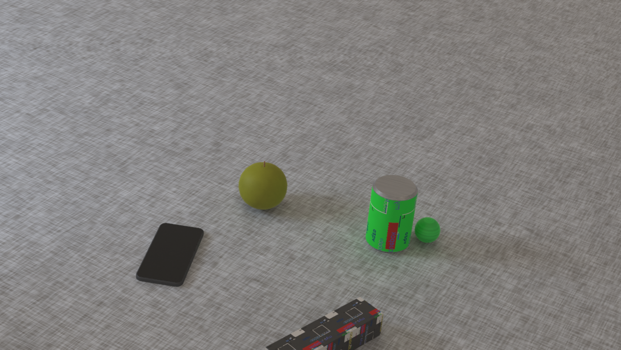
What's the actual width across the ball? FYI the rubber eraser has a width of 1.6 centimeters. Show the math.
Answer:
Depth ≈ 174.2 cm
Edges: (418, 221), (436, 238)
Size in the image = sqrt((436 - 418)^2 + (238 - 221)^2) = 25 px
Focal length ≈ 1050 px
Real size = depth * size in the image / focal length = 174.2 * 25 / 1050 = 4.1 cm
